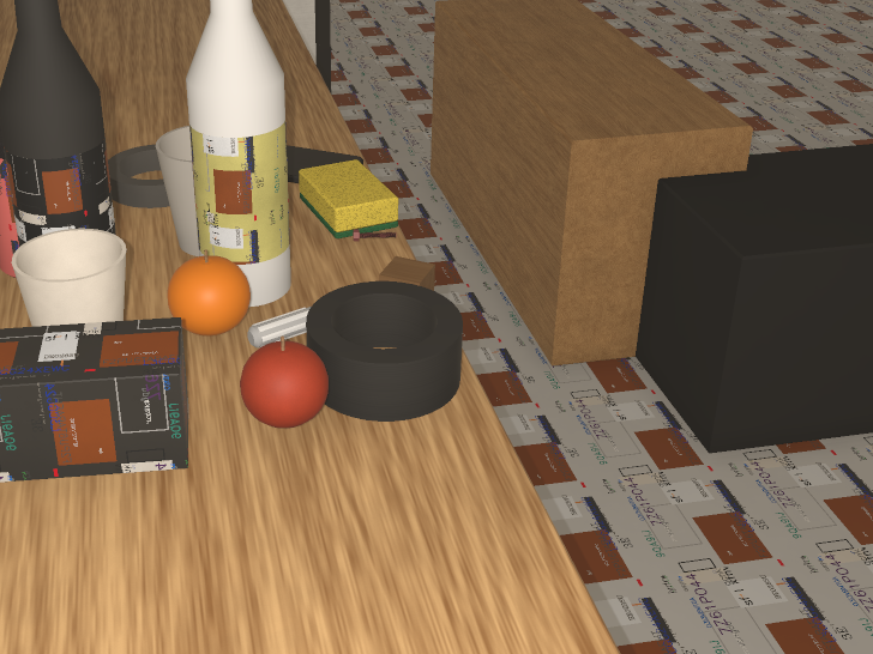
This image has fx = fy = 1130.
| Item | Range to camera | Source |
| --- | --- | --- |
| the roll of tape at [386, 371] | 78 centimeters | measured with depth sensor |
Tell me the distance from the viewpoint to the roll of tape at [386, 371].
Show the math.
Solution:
Depth ≈ 78.0 cm (from the question)
No estimate is needed, so the answer is 78.0 cm.
